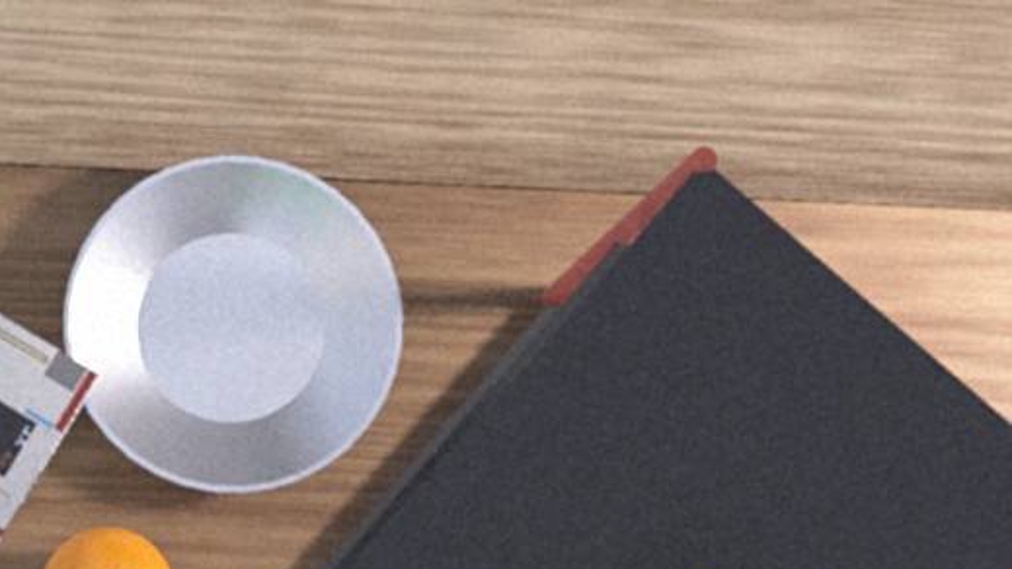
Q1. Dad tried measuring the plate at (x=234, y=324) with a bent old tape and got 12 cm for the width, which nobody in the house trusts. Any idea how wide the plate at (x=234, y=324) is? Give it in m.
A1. 0.16 m.

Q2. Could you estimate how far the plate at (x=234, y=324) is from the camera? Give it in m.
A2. 3.9 m.

